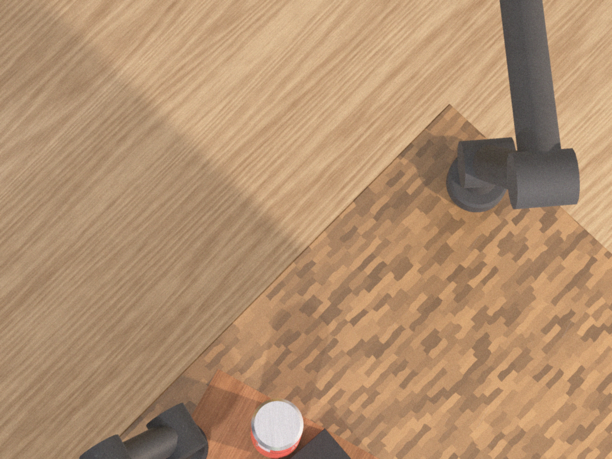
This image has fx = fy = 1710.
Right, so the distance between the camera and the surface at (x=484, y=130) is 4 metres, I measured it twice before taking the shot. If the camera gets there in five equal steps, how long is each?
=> 0.8 metres
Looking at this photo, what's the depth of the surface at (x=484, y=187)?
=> 2.8 metres
